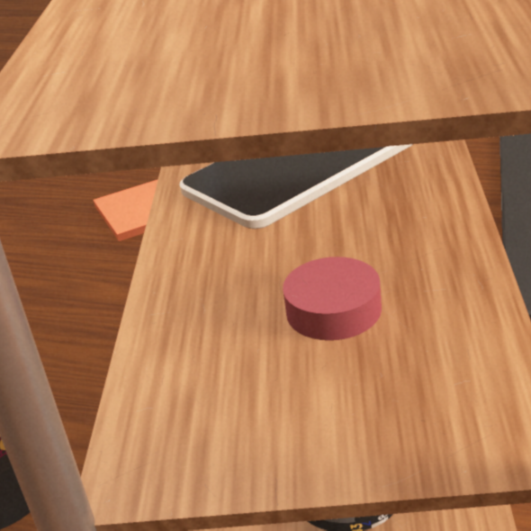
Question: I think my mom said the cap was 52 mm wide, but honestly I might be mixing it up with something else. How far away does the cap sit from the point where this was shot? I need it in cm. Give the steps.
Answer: Physical size: about 4.3 cm
Endpoints: (285, 303), (380, 293)
Apparent size = sqrt((380 - 285)^2 + (303 - 293)^2) = 96 px
Focal length: about 890 px
Depth = focal length * physical size / apparent size = 890 * 4.3 / 96 = 39.9 cm
